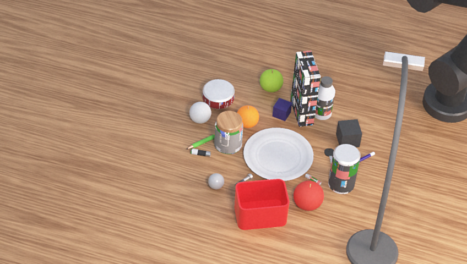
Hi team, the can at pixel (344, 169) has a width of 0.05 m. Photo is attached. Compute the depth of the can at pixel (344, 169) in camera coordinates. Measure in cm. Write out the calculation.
Physical size = 5.0 cm (given)
Opposite edges: (331, 166), (356, 171)
Size in pixels = √((356 − 331)² + (171 − 166)²) = 25 px
Focal length ≈ 1020 px
Distance from the camera = focal length × physical size / size in pixels = 1020 × 5.0 / 25 = 204.0 cm
